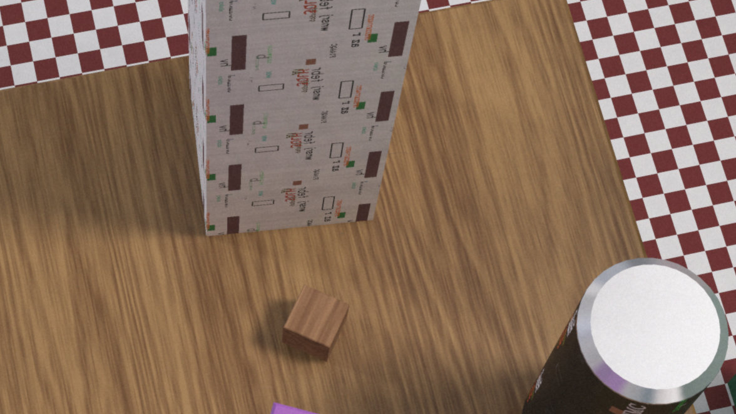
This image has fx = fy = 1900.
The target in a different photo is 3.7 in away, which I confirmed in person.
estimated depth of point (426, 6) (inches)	73.1
